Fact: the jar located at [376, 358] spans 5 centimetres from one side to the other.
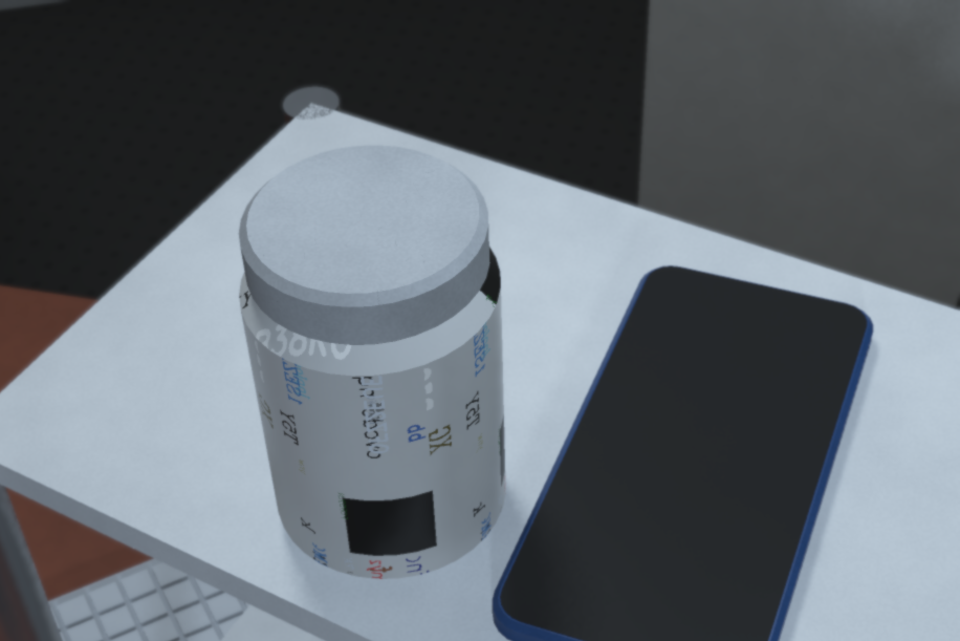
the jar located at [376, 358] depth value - 29 centimetres
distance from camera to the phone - 35 centimetres
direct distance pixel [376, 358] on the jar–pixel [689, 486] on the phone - 9 centimetres
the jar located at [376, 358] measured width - 5 centimetres
